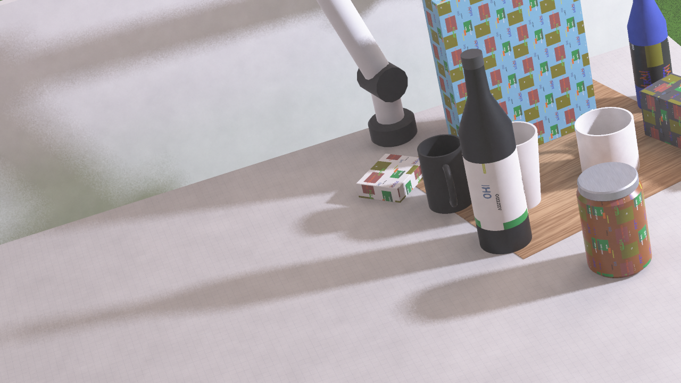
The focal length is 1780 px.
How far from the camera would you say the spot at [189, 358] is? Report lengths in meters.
2.46 m
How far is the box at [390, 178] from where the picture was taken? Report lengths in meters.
2.72 m
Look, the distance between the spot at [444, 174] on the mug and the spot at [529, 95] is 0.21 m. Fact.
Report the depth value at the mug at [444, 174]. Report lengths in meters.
2.57 m
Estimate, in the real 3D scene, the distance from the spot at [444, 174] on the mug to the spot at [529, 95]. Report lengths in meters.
0.21 m
